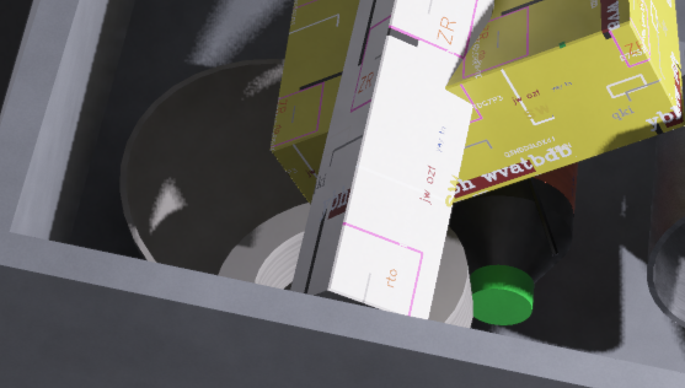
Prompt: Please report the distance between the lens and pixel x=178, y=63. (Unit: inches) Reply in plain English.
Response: Pixel x=178, y=63 has a depth from the camera of 37.2 inches.

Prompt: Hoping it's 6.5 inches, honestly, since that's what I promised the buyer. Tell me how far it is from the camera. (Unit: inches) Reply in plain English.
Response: The depth of pixel x=178, y=63 is 37.2 inches.

